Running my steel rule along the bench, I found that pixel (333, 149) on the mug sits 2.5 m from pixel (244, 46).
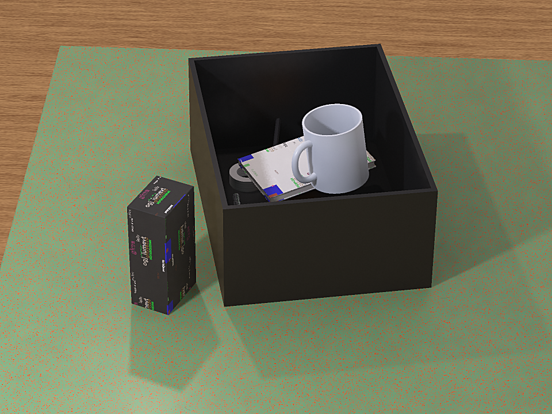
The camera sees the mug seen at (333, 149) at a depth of 3.6 m.
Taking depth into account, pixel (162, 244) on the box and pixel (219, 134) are 0.6 m apart.
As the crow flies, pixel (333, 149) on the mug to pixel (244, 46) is 2.5 m.
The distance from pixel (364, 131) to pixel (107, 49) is 0.7 m.
